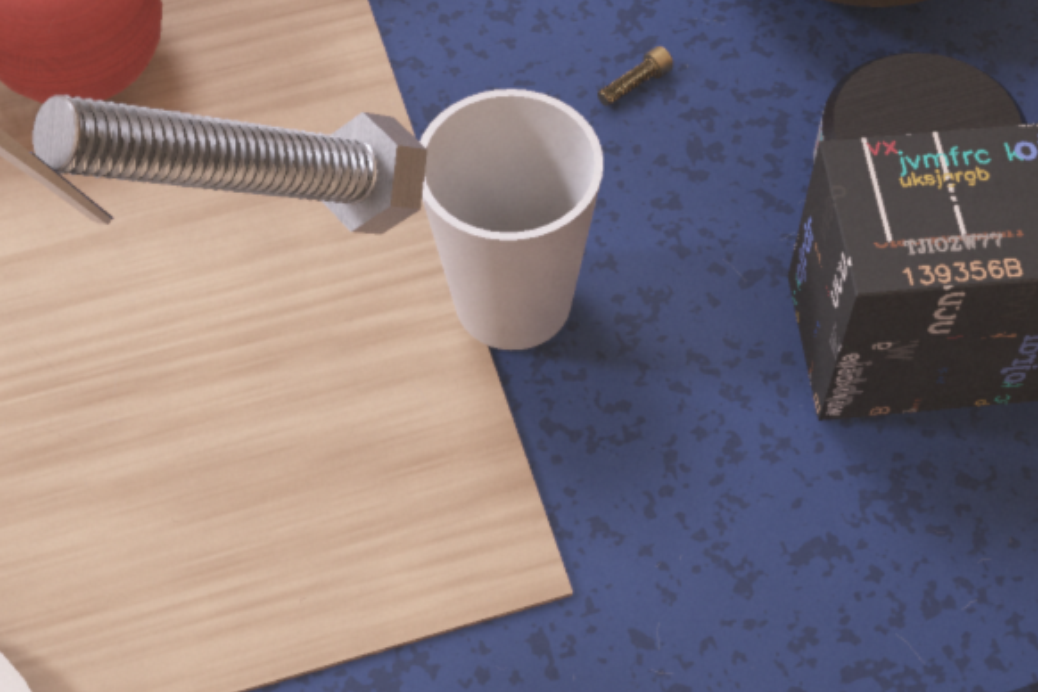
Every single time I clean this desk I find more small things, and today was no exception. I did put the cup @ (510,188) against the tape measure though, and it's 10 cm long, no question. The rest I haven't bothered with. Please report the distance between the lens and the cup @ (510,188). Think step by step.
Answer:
True size ≈ 10.0 cm (given)
Endpoints: (511, 90), (511, 348)
Size in the image = 348 − 90 = 258 px
Focal length ≈ 1630 px
Distance = focal length × true size / size in the image = 1630 × 10.0 / 258 = 63.2 cm
